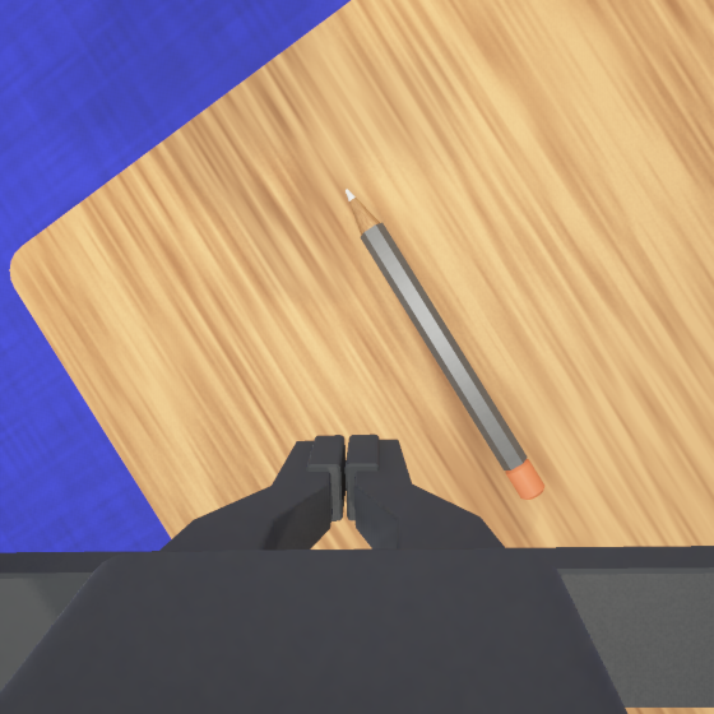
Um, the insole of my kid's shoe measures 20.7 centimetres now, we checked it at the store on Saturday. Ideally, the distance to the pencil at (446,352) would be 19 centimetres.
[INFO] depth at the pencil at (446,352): 17 centimetres.
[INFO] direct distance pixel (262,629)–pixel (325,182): 14.2 centimetres.
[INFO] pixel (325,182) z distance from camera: 17.8 centimetres.
